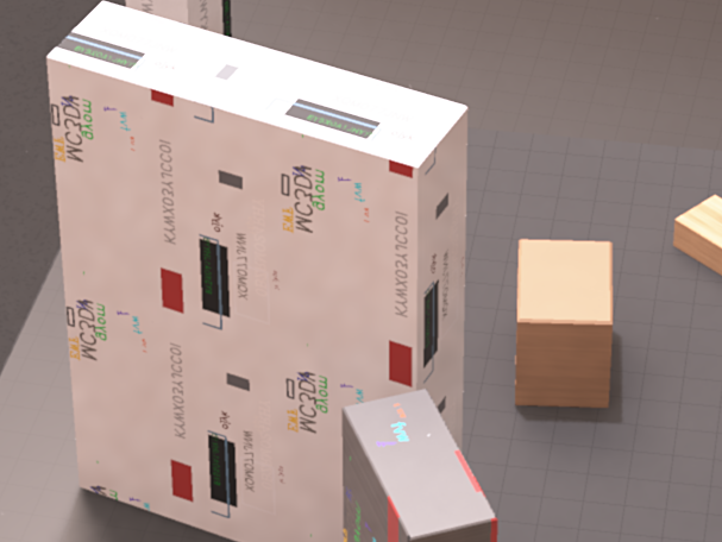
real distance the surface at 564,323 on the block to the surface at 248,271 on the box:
22 cm
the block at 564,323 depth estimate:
174 cm
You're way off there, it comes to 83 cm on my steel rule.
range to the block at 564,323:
83 cm
